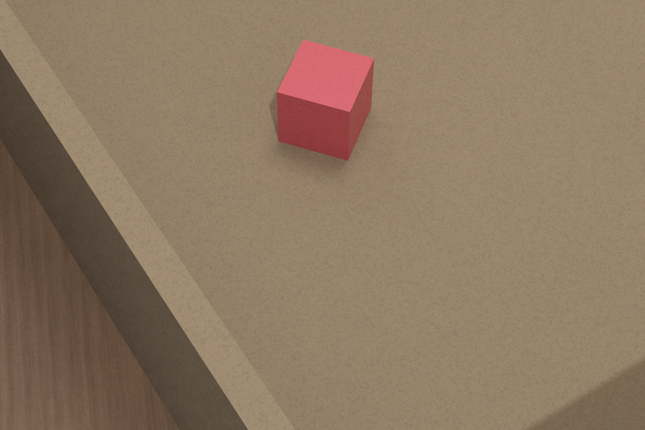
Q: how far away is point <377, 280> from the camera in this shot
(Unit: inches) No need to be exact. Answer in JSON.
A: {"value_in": 15}
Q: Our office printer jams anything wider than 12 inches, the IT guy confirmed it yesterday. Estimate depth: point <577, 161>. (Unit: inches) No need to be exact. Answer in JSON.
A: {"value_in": 16}
